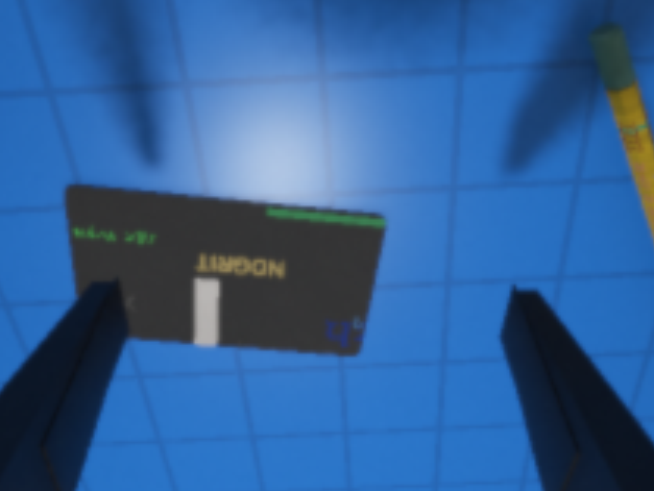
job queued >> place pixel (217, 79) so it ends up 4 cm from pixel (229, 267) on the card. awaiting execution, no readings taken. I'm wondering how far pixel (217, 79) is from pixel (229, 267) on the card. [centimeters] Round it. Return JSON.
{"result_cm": 6}

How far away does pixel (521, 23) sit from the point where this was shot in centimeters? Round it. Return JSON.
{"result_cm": 13}

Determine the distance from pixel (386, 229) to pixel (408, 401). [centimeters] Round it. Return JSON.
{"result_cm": 7}

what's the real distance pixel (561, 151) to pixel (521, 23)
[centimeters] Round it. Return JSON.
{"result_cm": 4}

